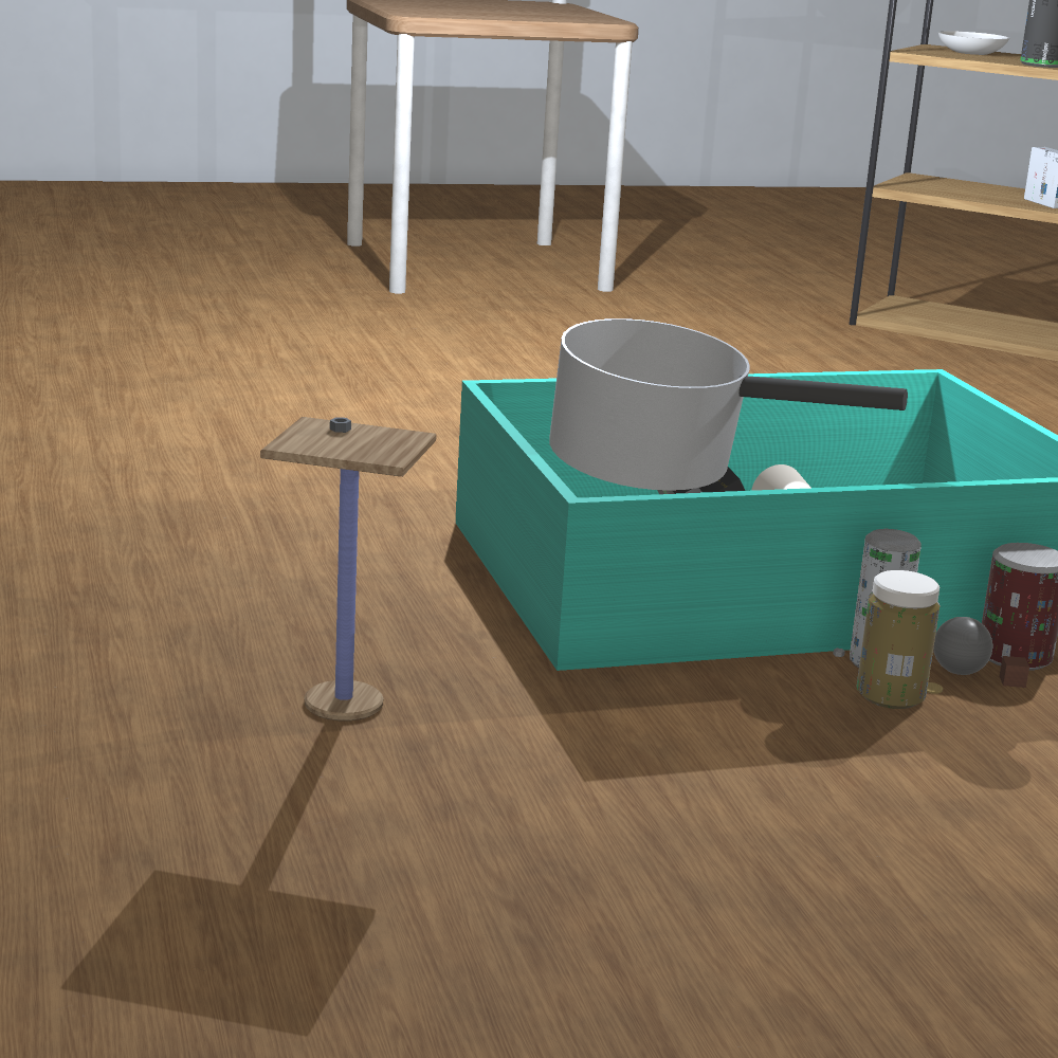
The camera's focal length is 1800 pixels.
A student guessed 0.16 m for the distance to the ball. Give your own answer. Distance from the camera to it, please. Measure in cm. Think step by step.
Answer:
Physical size ≈ 5.4 cm
Endpoints: (934, 645), (991, 645)
Size in pixels = 991 - 934 = 57 px
Distance = focal length * physical size / size in pixels = 1800 * 5.4 / 57 = 170.5 cm
